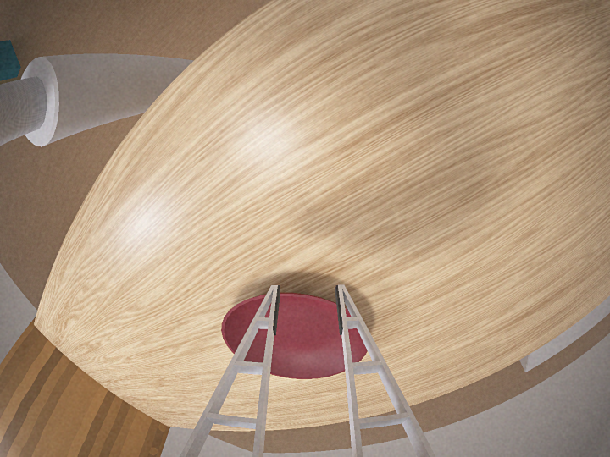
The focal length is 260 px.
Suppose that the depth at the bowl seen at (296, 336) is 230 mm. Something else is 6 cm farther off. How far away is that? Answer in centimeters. 29 cm
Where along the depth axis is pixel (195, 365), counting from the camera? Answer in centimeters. 29.1 cm
